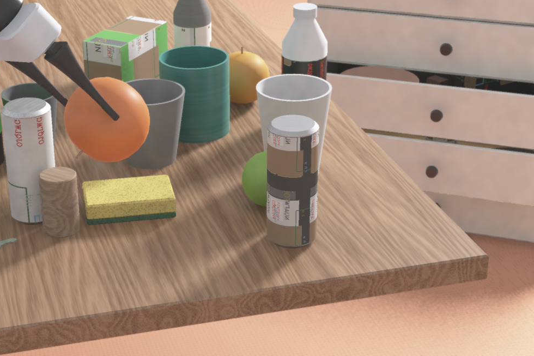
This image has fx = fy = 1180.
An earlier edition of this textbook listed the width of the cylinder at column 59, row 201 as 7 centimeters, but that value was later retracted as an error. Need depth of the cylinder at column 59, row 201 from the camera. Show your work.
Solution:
True size ≈ 4.0 cm
Opposite edges: (41, 203), (78, 200)
Apparent size = √((78 - 41)² + (203 - 200)²) = 37 px
Depth = focal length × true size / apparent size = 1180 × 4.0 / 37 = 127.6 cm
